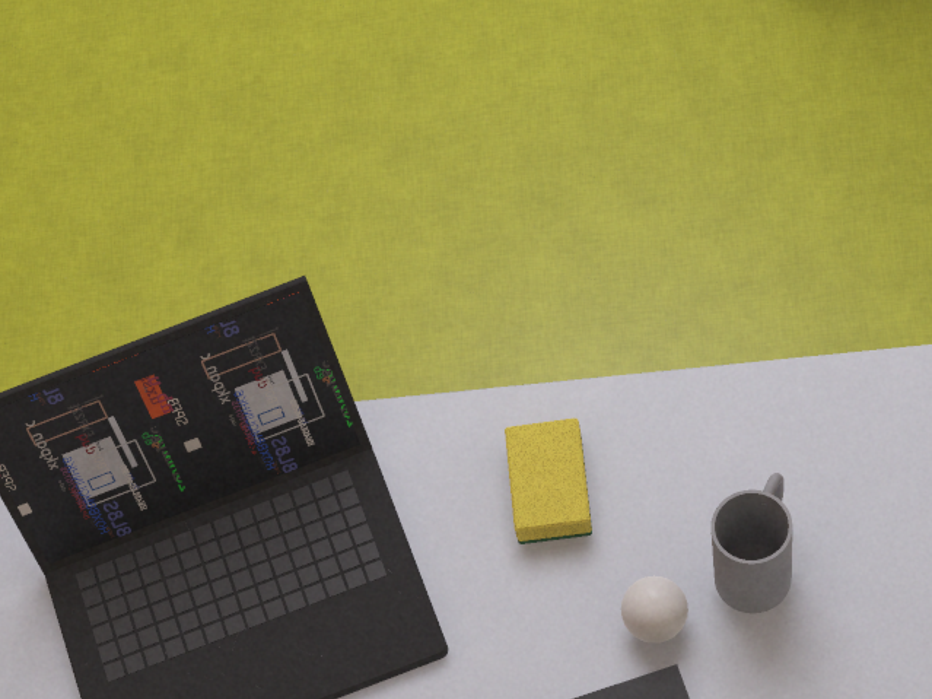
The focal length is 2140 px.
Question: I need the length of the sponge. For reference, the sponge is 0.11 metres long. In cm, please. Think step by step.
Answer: Actual size = 11.0 cm (your figure)
No estimate is needed, so the answer is 11.0 cm.
